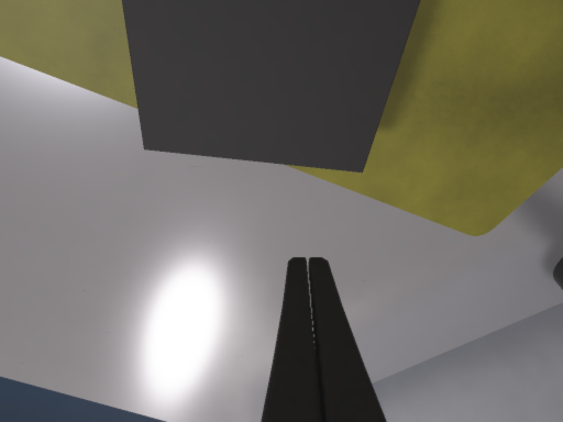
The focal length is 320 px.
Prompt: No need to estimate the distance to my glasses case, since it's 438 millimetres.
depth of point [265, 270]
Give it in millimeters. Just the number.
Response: 337

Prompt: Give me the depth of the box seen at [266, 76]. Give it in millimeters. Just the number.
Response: 156

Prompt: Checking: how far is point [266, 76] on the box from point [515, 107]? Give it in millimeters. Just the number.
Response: 194

